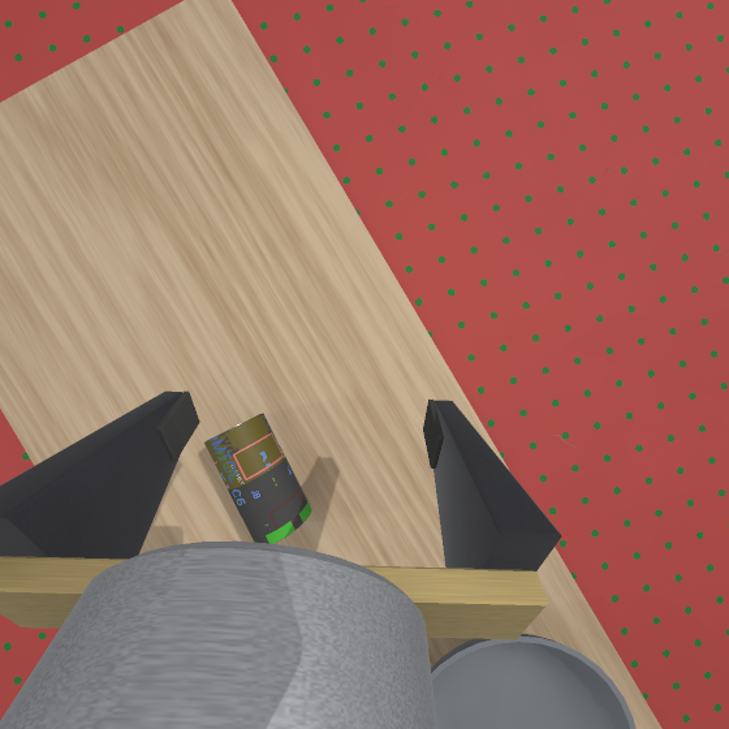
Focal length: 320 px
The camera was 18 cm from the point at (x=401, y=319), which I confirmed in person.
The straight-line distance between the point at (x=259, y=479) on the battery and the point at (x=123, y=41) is 25.2 cm.
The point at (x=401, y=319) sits 18 cm from the camera.
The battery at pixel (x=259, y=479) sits 14.8 cm from the camera.
